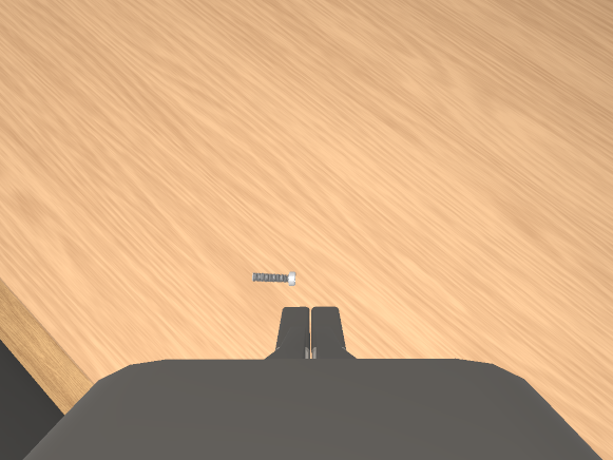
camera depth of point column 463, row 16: 44 centimetres
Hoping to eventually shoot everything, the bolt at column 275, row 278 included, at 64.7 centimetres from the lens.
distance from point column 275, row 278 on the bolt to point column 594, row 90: 38.7 centimetres
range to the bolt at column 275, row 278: 33.5 centimetres
